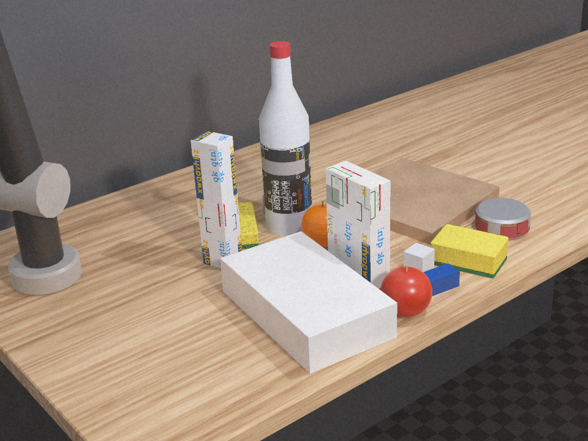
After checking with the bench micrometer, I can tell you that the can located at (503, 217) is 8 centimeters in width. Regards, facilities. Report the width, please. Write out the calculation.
Physical span = 8.0 cm (your figure)
No estimate is needed, so the answer is 8.0 cm.
